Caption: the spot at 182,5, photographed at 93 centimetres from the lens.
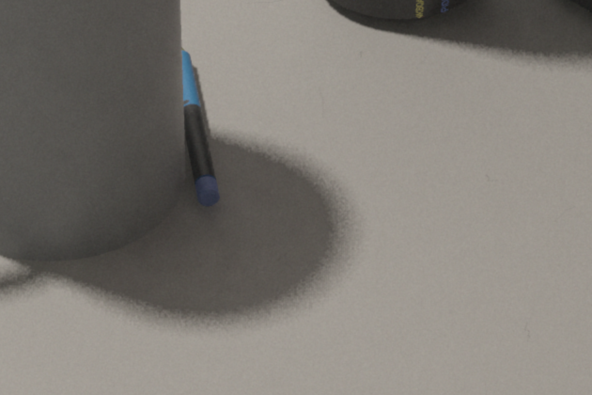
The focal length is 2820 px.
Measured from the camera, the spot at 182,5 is 93 centimetres away.
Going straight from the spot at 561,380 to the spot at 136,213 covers 13.6 centimetres.
